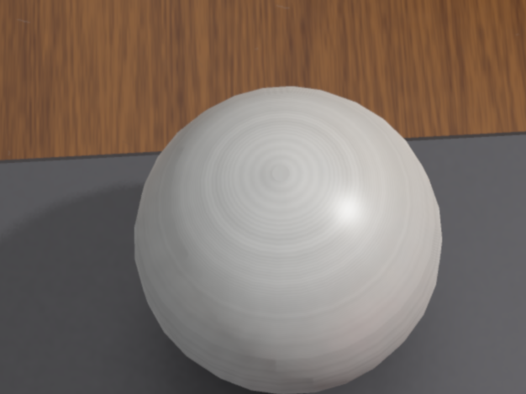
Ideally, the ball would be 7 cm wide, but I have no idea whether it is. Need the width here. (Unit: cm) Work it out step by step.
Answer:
Depth ≈ 33.9 cm
Opposite edges: (137, 218), (438, 262)
Size in pixels = √((438 - 137)² + (262 - 218)²) = 304 px
Focal length ≈ 1610 px
Actual size = depth · size in pixels / focal length = 33.9 · 304 / 1610 = 6.4 cm
